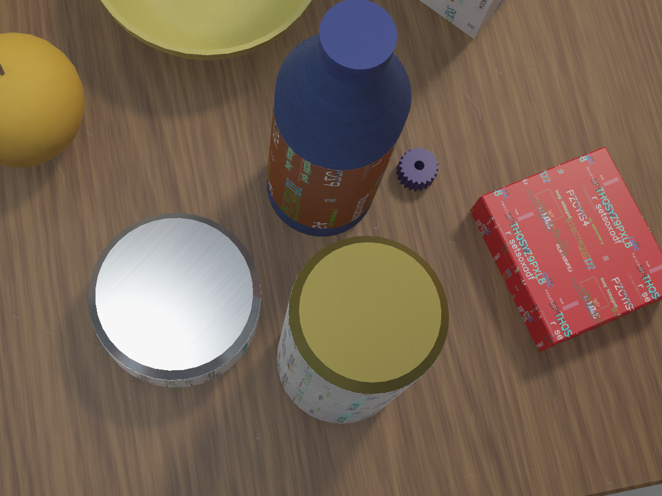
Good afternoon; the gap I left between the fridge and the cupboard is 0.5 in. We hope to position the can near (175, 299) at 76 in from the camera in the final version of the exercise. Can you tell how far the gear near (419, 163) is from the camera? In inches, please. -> The z-distance from the camera to the gear near (419, 163) is 21.3 in.
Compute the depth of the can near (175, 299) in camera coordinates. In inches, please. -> The can near (175, 299) has a depth from the camera of 18.9 in.
